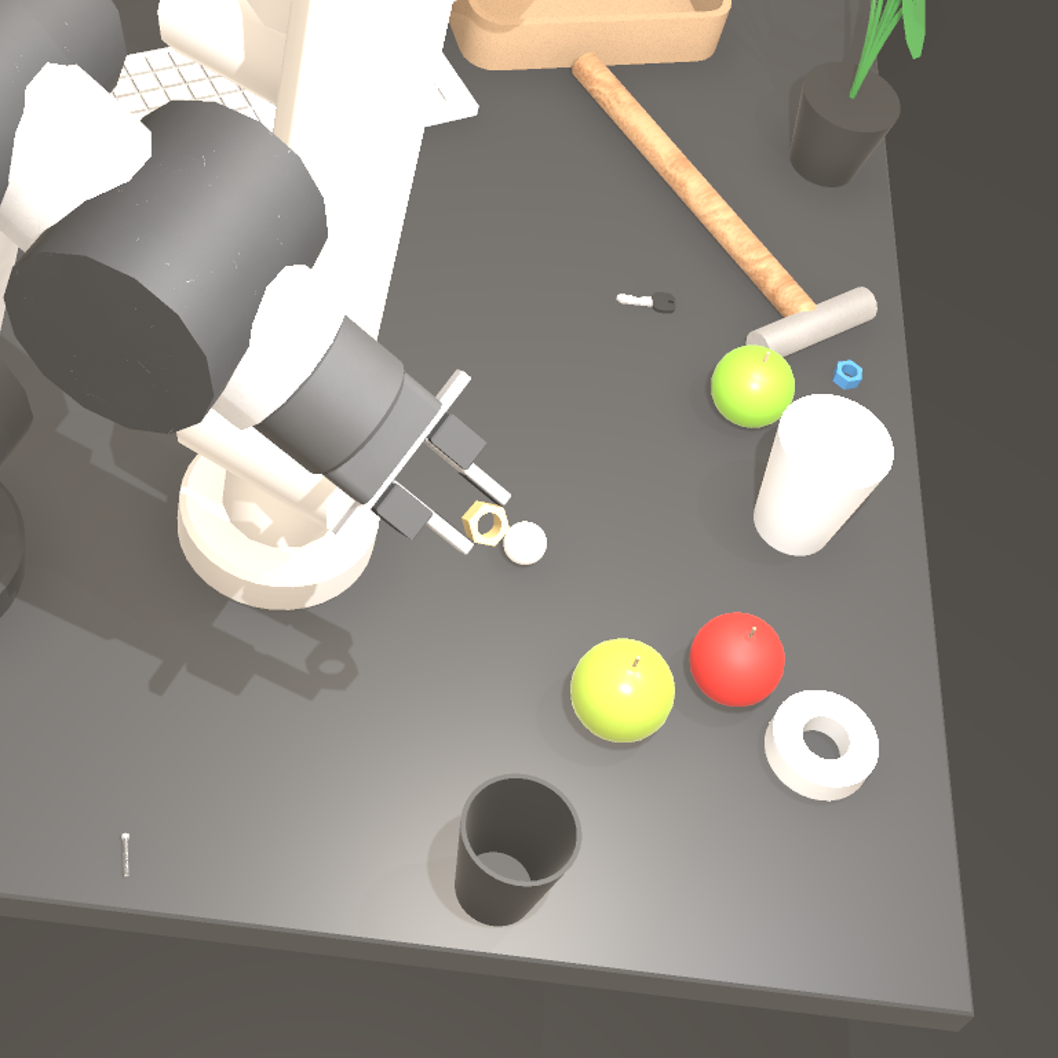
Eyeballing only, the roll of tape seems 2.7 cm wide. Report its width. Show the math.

Distance ≈ 123.5 cm
Edge pixels: (777, 712), (865, 778)
Span in pixels = √((865 − 777)² + (778 − 712)²) = 110 px
Focal length ≈ 1910 px
Actual span = distance × span in pixels ÷ focal length = 123.5 × 110 ÷ 1910 = 7.1 cm
